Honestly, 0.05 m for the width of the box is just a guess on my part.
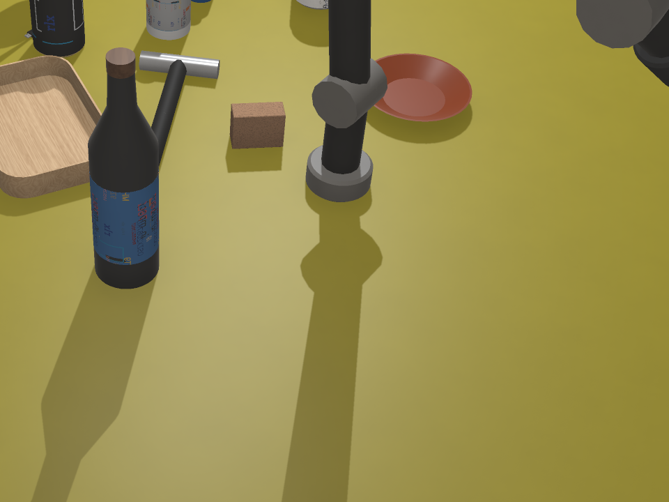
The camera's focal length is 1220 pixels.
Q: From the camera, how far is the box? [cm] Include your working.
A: Real span ≈ 7.1 cm
Edge pixels: (230, 126), (284, 124)
Span in the image = √((284 - 230)² + (126 - 124)²) = 54 px
Distance = focal length × real span / span in the image = 1220 × 7.1 / 54 = 160.4 cm
